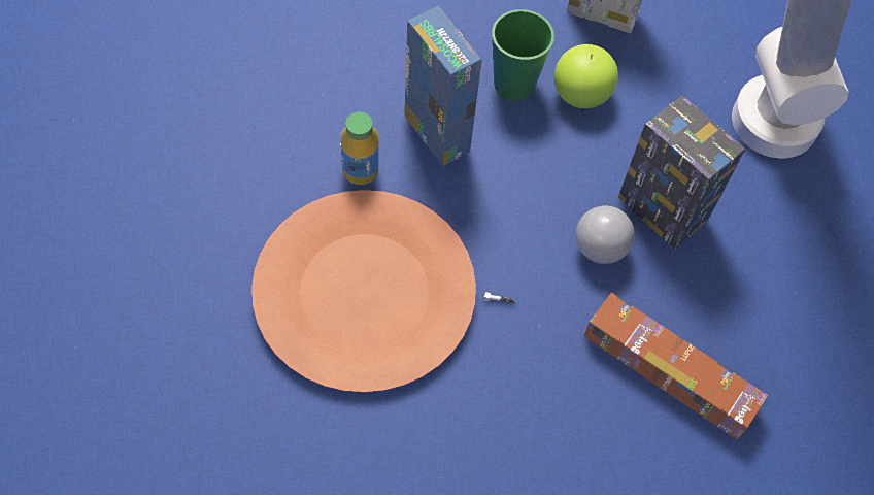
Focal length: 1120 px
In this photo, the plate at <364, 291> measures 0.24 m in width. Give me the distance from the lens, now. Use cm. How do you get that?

True span: about 24.0 cm (your figure)
Endpoints: (253, 283), (474, 298)
Apparent span = sqrt((474 - 253)^2 + (298 - 283)^2) = 222 px
Depth = focal length * true span / apparent span = 1120 * 24.0 / 222 = 121.1 cm
